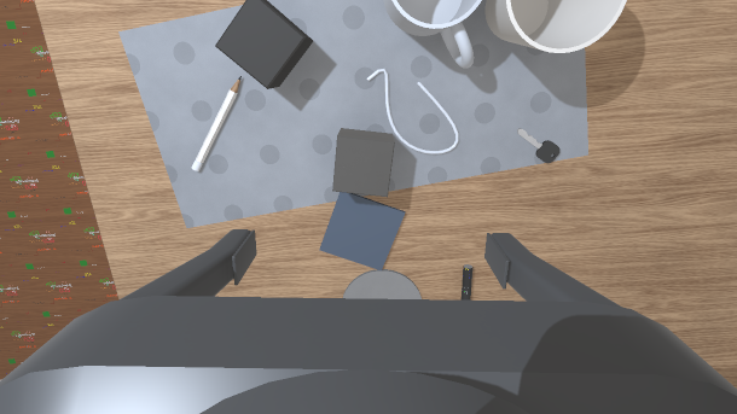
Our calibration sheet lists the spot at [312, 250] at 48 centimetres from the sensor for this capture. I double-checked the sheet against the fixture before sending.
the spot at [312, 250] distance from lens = 48 centimetres
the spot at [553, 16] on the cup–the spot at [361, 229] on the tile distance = 27.4 centimetres
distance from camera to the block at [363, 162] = 39.4 centimetres
